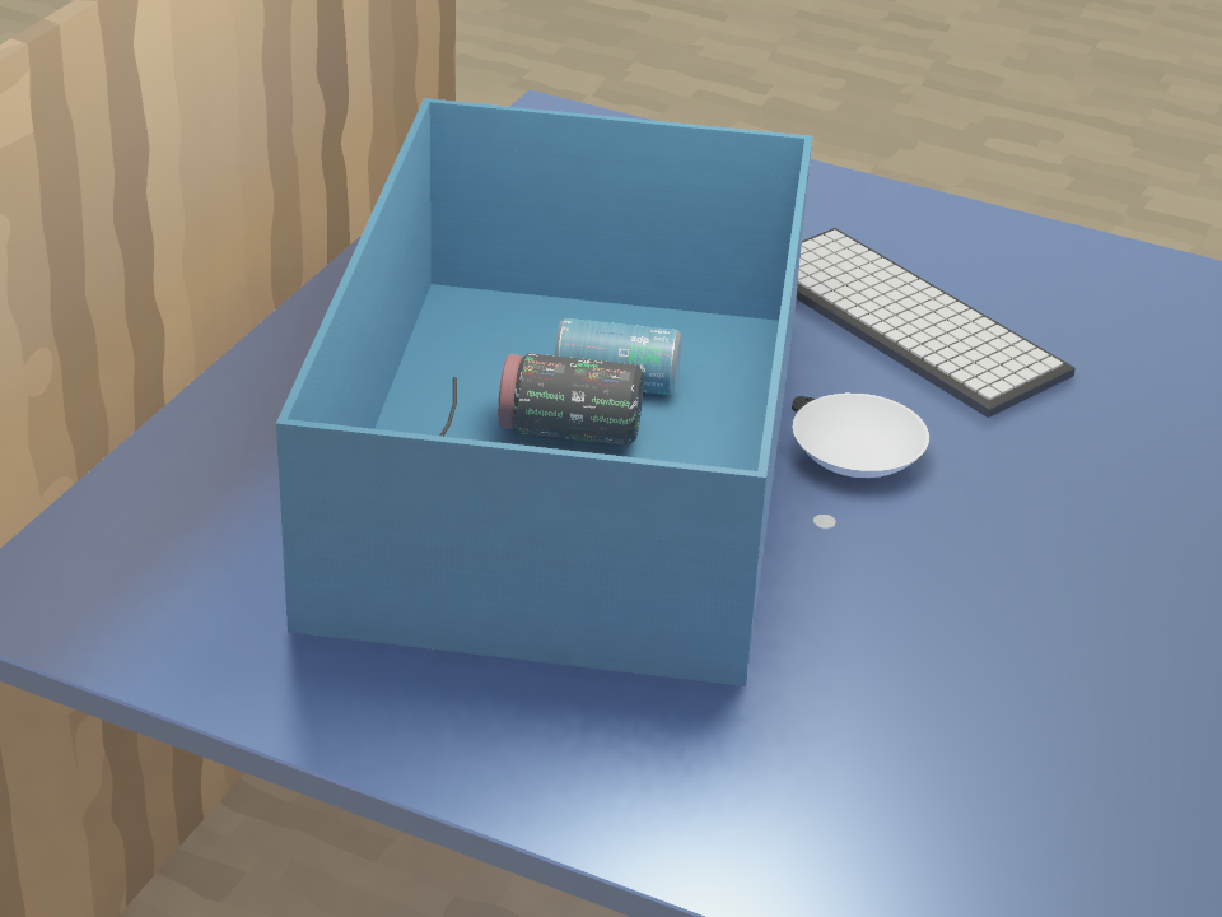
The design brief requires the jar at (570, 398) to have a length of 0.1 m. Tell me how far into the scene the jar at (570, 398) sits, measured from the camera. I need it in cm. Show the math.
Actual size ~ 13.7 cm
Endpoints: (499, 390), (641, 405)
Size in pixels = sqrt((641 - 499)**2 + (405 - 390)**2) = 143 px
Focal length ~ 2260 px
Depth = focal length * actual size / size in pixels = 2260 * 13.7 / 143 = 216.5 cm
